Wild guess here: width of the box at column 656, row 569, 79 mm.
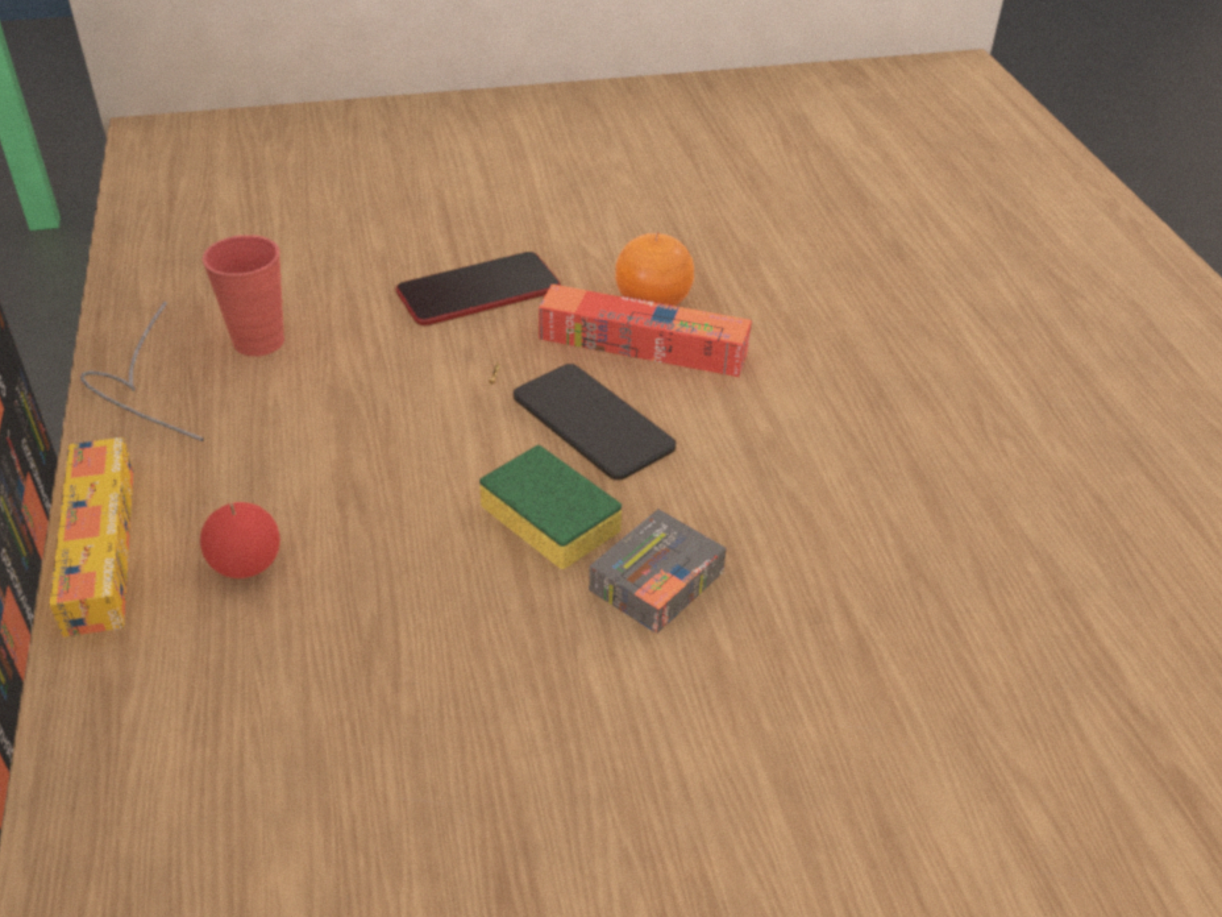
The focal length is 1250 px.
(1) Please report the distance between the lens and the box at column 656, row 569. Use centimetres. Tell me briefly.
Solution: Somewhere near 95.4 cm.
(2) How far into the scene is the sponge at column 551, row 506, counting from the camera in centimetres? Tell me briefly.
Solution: Close to 100 cm.
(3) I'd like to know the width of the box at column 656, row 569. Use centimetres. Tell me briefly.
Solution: Probably around 9 cm.
